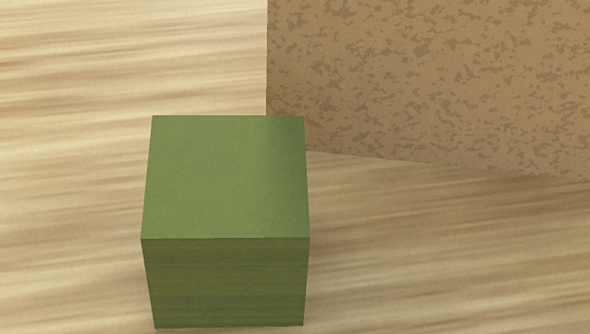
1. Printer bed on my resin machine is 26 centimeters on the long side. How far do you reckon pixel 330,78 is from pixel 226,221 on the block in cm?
About 6 centimeters.
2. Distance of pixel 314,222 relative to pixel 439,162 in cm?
About 4 centimeters.
